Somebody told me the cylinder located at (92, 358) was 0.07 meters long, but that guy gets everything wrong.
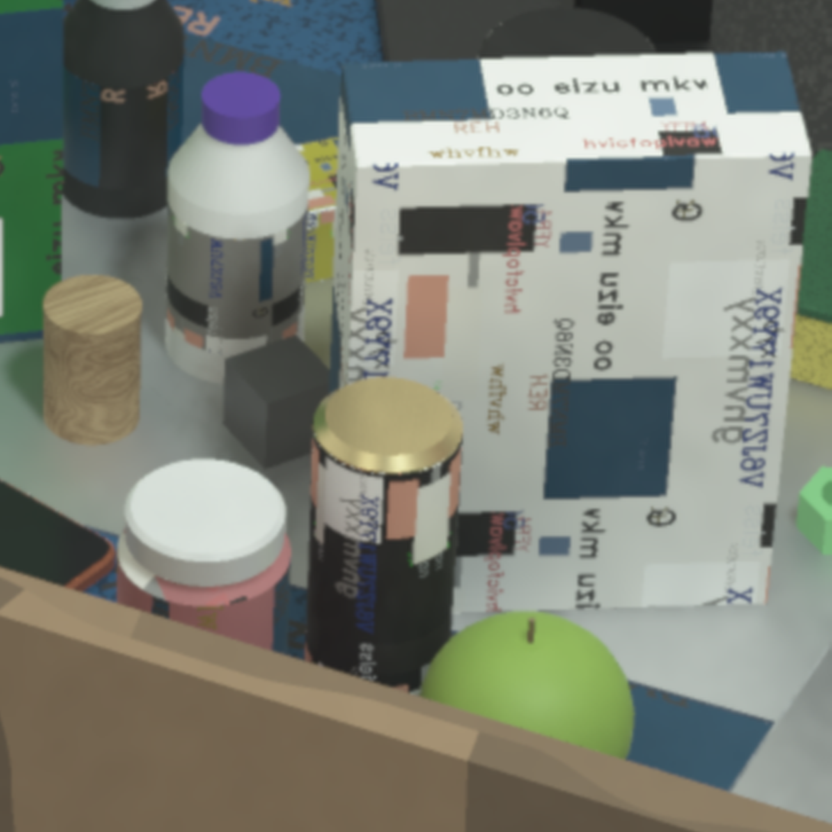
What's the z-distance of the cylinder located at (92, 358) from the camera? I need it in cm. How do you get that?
Actual size ≈ 6.5 cm
Edges: (92, 276), (92, 443)
Size in the image = 443 - 276 = 167 px
Focal length ≈ 6010 px
Distance = focal length × actual size / size in the image = 6010 × 6.5 / 167 = 233.9 cm
